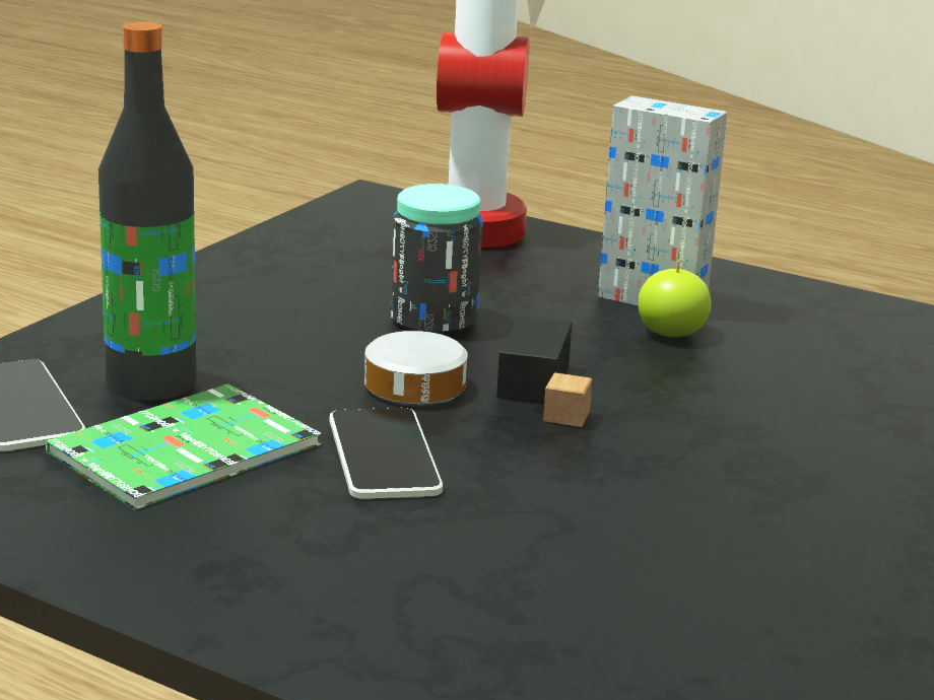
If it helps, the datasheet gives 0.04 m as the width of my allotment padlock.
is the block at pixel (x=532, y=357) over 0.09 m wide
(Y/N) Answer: N
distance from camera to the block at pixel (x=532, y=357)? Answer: It's about 1.48 m away.
